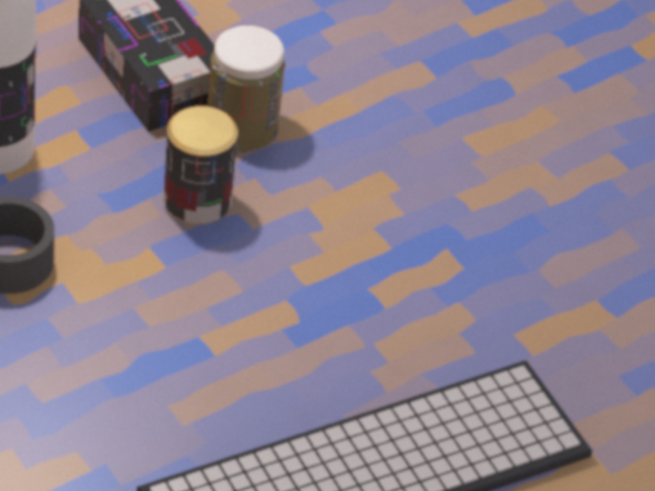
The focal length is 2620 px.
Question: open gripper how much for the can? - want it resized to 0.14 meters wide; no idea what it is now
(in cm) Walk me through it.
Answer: Distance from the camera ≈ 275.5 cm
Edge pixels: (166, 162), (233, 167)
Size in pixels = √((233 - 166)² + (167 - 162)²) = 67 px
Physical size = distance from the camera × size in pixels / focal length = 275.5 × 67 / 2620 = 7.0 cm
